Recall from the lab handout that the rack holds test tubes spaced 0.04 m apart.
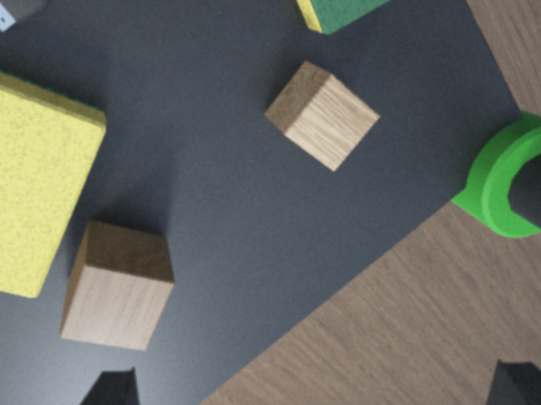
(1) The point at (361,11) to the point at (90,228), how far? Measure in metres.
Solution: around 0.198 m
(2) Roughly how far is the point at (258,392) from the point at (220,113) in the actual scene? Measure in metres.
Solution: around 1.328 m
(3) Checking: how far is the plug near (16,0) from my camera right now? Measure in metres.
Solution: around 0.218 m
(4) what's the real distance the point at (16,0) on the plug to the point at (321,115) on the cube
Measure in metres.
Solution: around 0.165 m
